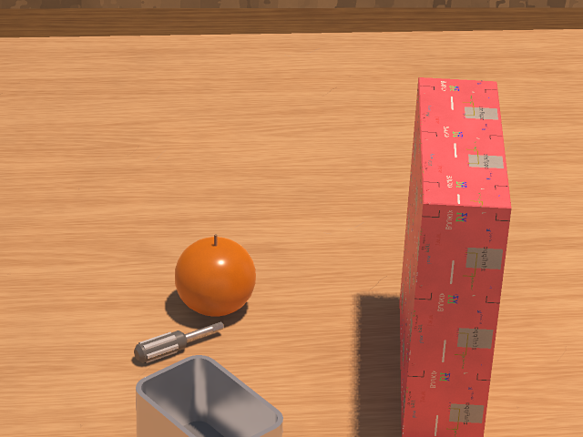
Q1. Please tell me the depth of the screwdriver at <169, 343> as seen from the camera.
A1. 1.37 metres.

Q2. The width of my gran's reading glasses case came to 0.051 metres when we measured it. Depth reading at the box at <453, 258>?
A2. 1.21 metres.

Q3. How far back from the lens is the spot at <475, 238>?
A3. 1.2 metres.

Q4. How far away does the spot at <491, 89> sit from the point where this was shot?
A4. 1.33 metres.

